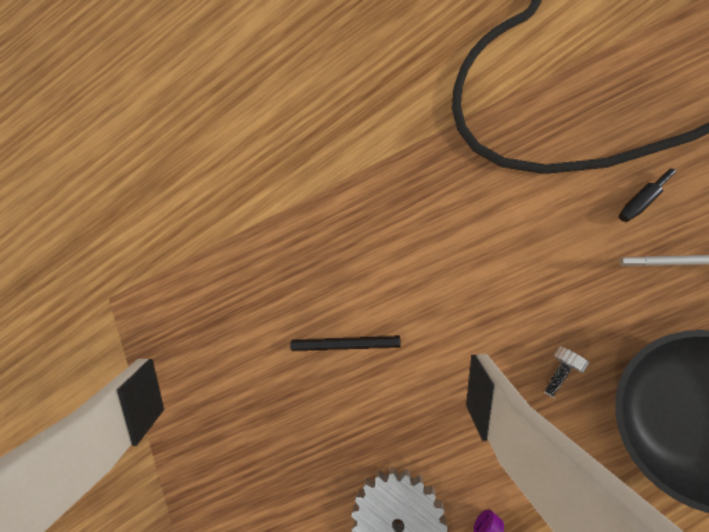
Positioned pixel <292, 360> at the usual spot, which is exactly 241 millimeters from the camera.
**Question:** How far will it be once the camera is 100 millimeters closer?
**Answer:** That comes to 141 millimeters.

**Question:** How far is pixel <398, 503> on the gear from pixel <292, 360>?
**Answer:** Straight line: 114 millimeters.

